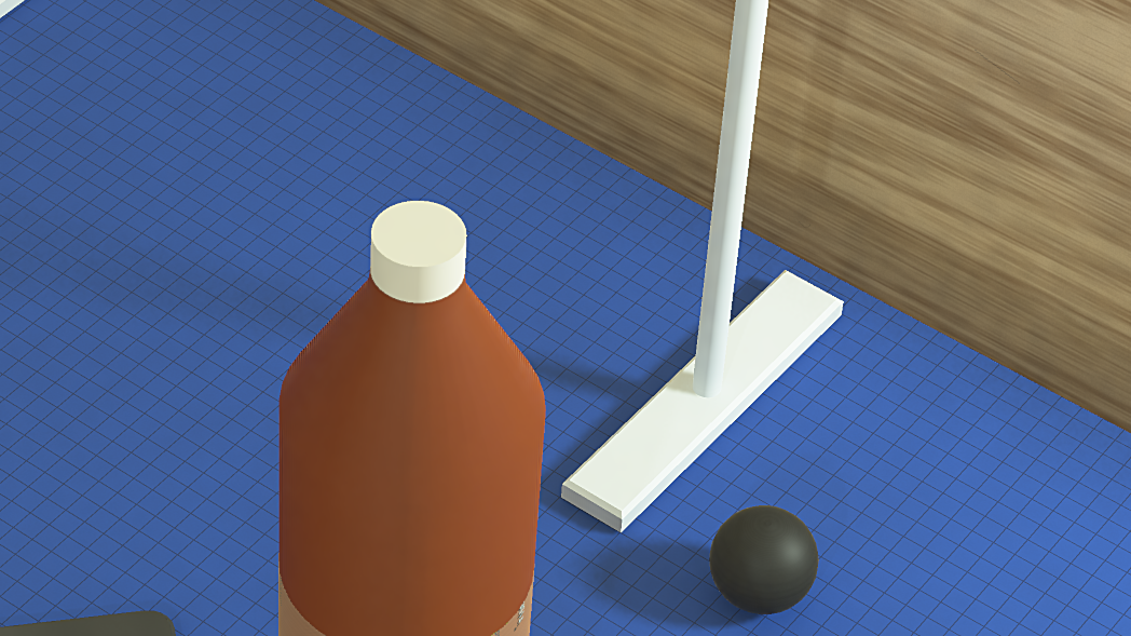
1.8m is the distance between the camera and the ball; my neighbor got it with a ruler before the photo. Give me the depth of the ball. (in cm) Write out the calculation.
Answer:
Depth ≈ 180.0 cm (as stated)
So the depth is 180.0 cm.
